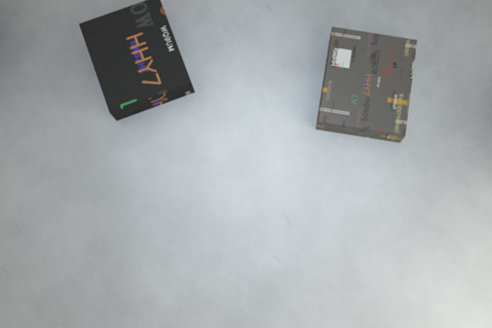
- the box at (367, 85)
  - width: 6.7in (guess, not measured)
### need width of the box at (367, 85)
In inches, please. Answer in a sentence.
I'd say 2.9in.

